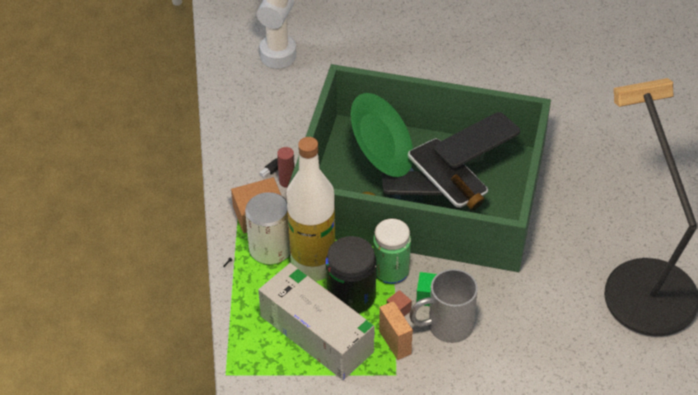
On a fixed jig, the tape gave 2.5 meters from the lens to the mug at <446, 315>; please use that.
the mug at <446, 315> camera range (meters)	2.5
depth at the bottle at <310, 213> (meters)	2.5
